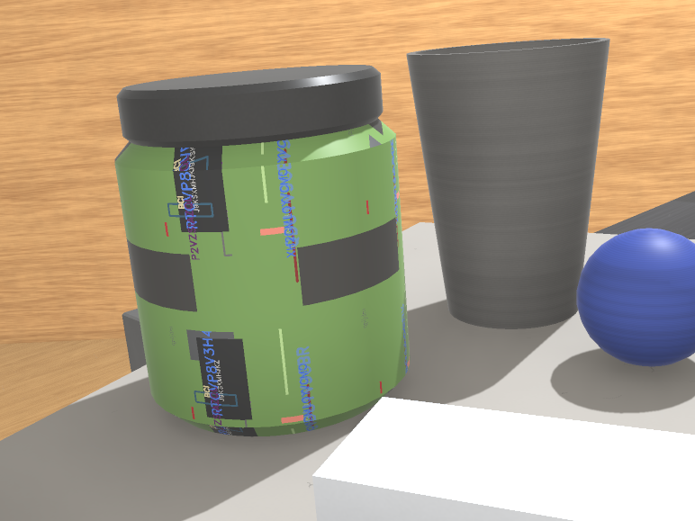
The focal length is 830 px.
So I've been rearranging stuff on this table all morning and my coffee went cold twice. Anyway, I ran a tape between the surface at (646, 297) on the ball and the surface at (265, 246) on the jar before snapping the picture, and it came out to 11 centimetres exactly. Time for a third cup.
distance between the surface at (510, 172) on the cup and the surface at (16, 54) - 246 centimetres
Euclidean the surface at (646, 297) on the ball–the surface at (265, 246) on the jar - 11 centimetres
